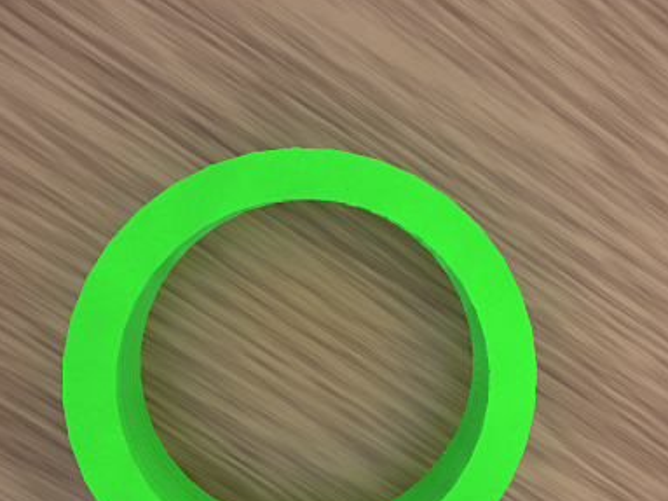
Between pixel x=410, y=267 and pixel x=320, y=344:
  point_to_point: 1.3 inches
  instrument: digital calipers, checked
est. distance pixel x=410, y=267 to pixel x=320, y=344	1.3 inches
